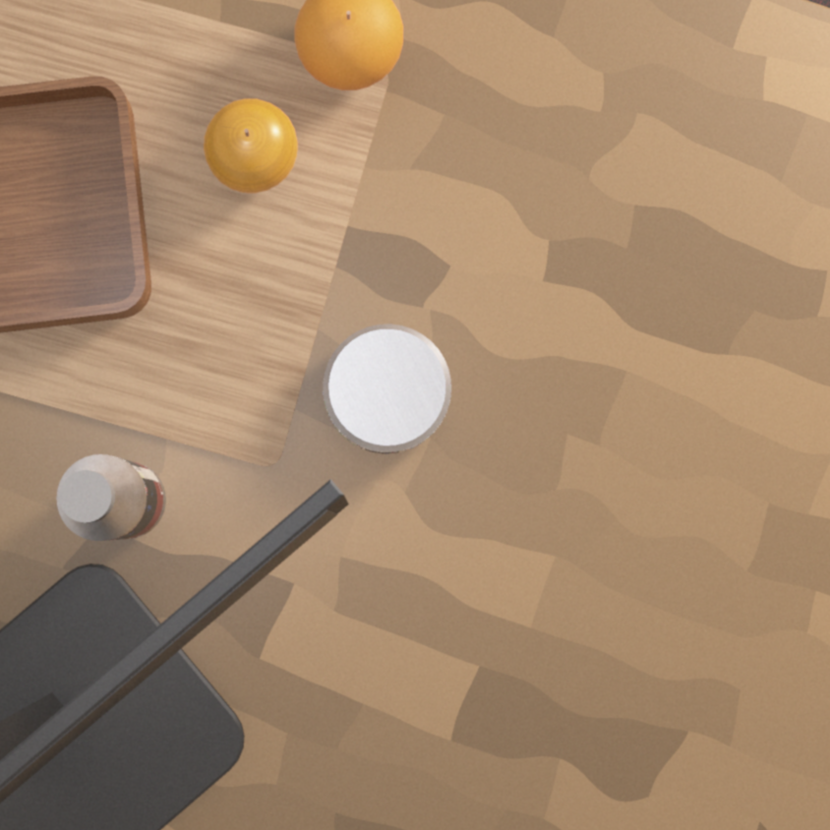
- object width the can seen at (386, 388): 84 mm
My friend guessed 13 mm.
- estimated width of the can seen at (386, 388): 84 mm
